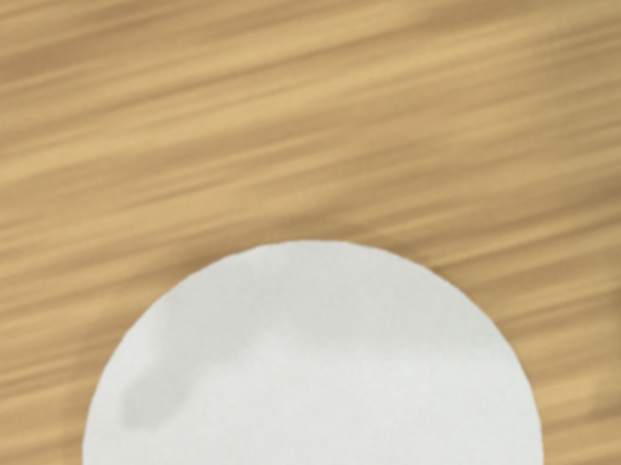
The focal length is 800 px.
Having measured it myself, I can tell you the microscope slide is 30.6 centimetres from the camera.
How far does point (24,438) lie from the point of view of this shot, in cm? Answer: 18 centimetres.
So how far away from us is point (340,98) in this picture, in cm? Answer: 17.5 centimetres.
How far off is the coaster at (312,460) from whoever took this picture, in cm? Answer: 17.7 centimetres.
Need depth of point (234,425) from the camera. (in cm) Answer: 17.6 centimetres.
